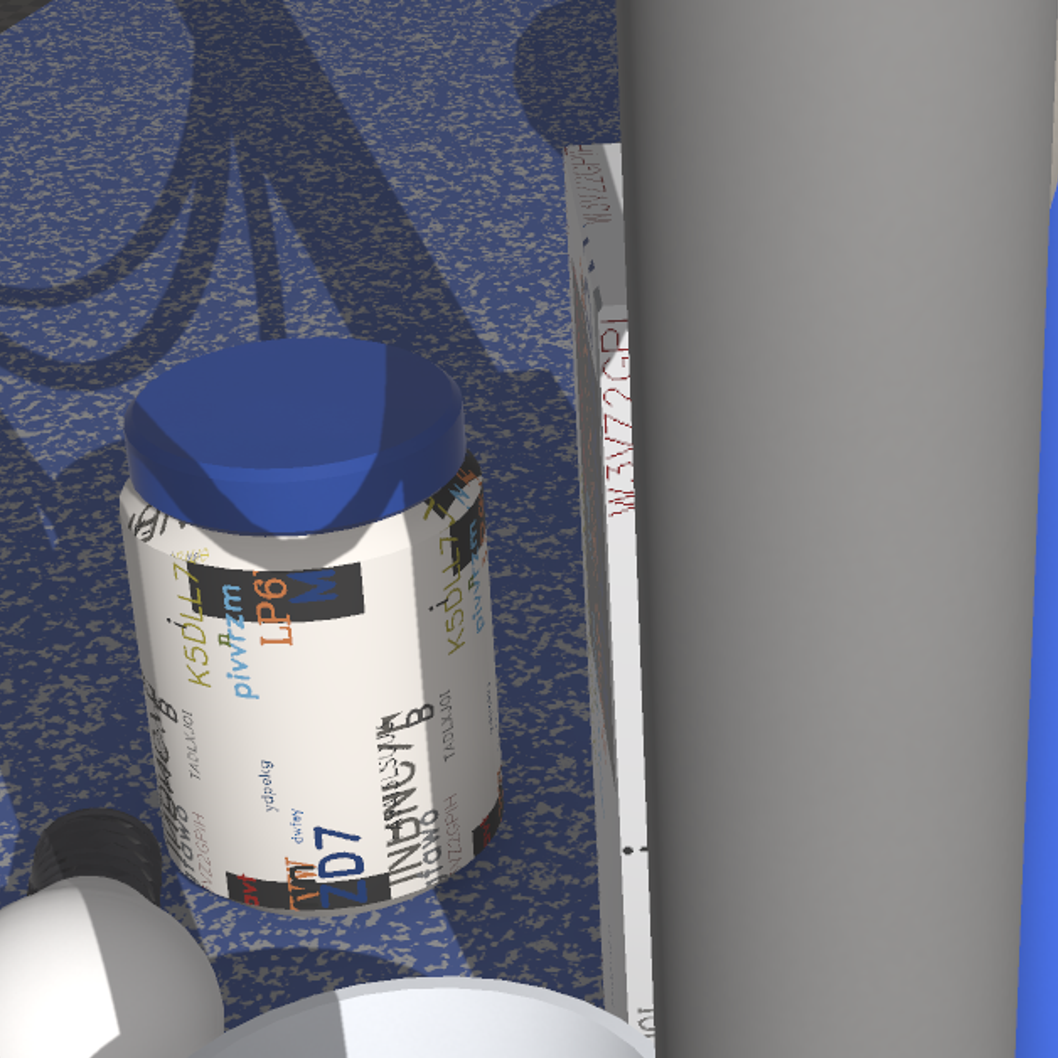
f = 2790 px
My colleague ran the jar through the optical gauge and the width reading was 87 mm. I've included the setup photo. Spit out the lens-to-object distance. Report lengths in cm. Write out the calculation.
Actual span ≈ 8.7 cm, as given
Opposite edges: (137, 639), (491, 614)
Span in the image = √((491 − 137)² + (639 − 614)²) = 355 px
Distance = focal length × actual span / span in the image = 2790 × 8.7 / 355 = 68.4 cm
